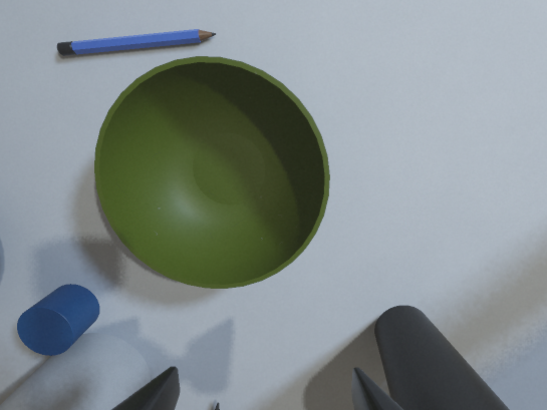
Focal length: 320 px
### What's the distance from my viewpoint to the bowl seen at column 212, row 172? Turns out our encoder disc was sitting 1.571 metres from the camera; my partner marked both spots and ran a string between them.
0.236 metres

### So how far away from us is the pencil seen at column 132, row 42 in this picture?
0.213 metres

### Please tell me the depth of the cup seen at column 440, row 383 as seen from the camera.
0.174 metres

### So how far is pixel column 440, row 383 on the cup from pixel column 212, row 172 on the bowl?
0.195 metres

